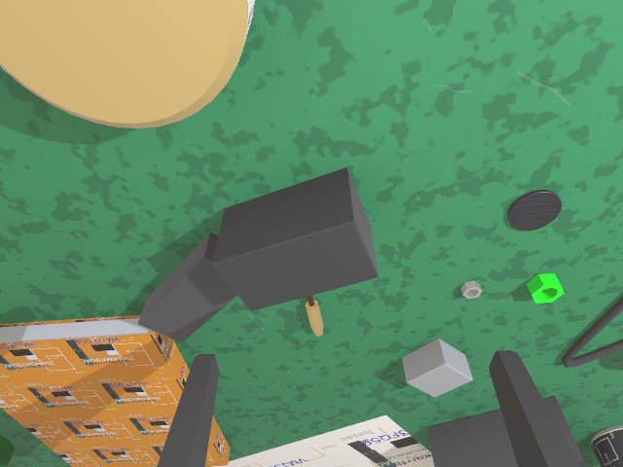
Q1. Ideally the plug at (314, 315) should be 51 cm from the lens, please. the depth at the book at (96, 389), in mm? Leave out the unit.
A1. 302

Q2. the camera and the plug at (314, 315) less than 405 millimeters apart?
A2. yes

